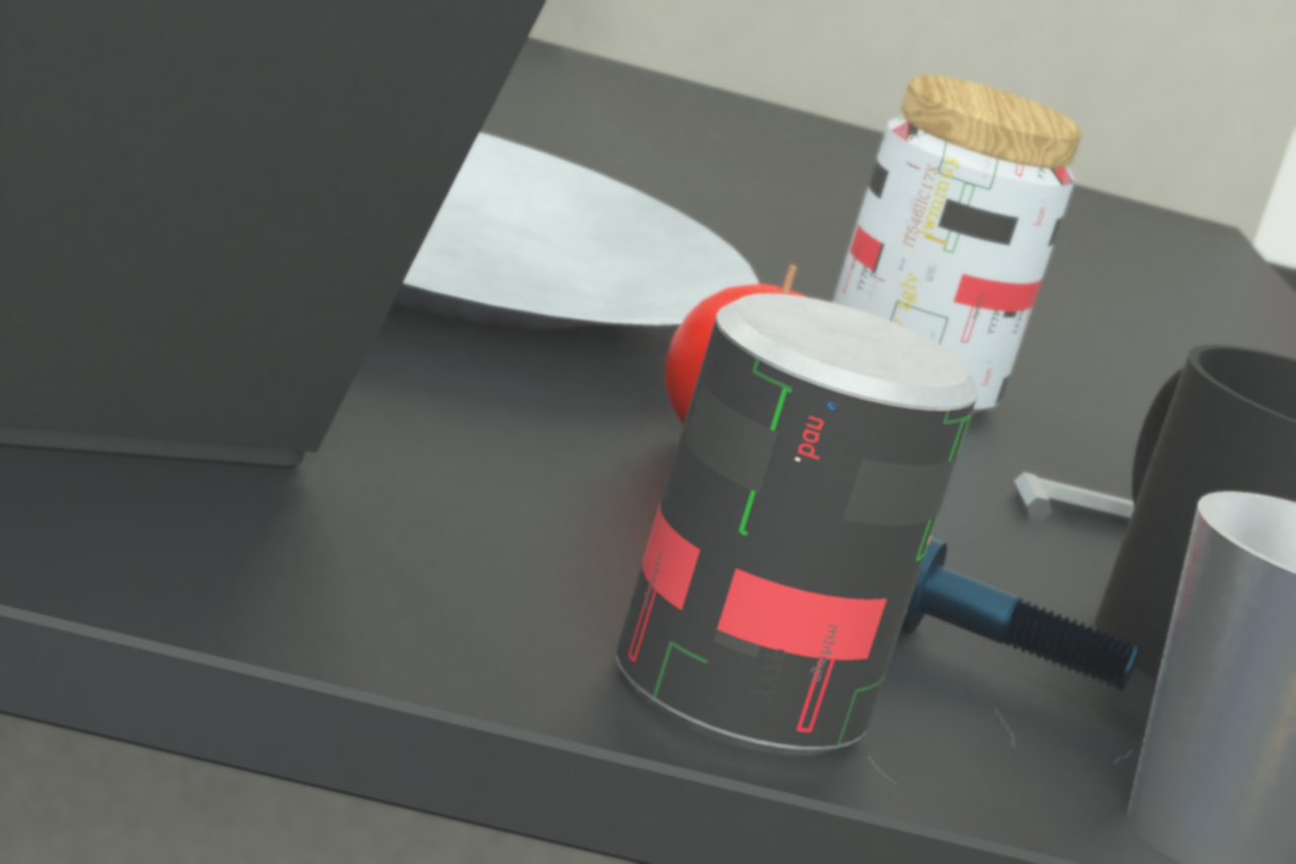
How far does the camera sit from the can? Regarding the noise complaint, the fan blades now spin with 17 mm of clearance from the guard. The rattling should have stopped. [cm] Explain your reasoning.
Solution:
Actual size ≈ 12.6 cm
Edge pixels: (722, 741), (861, 311)
Apparent size = √((861 - 722)² + (741 - 311)²) = 452 px
Focal length ≈ 2990 px
Distance = focal length · actual size / apparent size = 2990 · 12.6 / 452 = 83.3 cm
